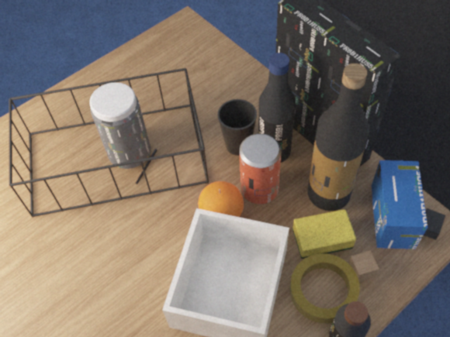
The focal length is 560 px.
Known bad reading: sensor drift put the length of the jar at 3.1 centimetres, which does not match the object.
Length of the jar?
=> Approx. 13.8 centimetres.
